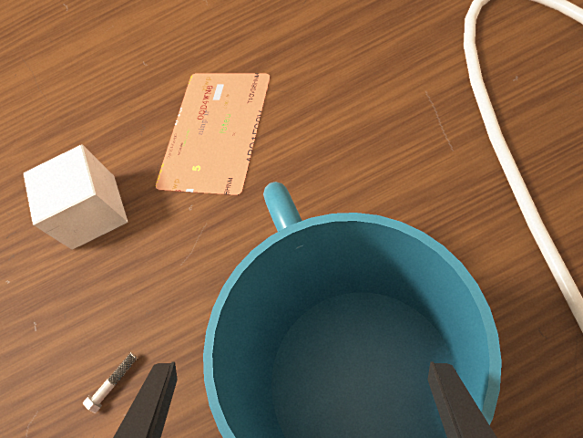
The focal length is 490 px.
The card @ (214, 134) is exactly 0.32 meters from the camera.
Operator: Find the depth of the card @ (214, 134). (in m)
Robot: 0.32 meters.
